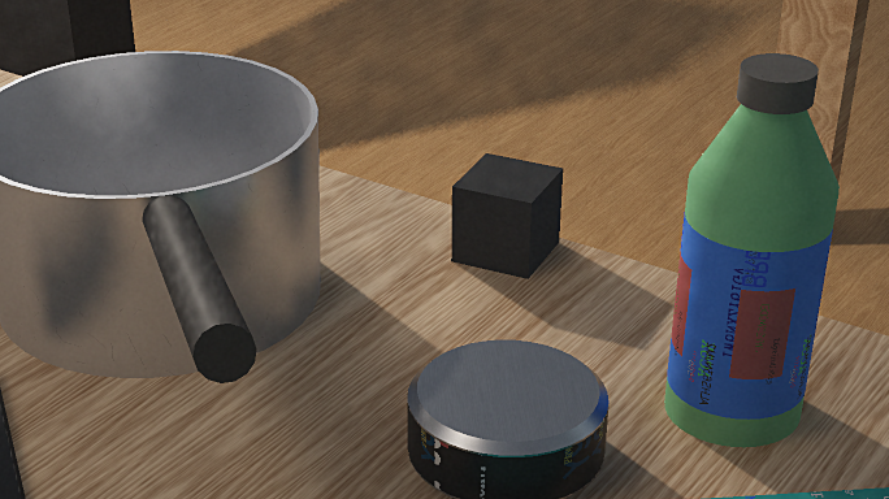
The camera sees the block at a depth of 0.775 m.
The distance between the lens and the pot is 0.677 m.
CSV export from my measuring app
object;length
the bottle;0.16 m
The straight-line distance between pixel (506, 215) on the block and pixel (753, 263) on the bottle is 0.178 m.
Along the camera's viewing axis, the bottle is 0.586 m out.
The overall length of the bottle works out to 0.16 m.
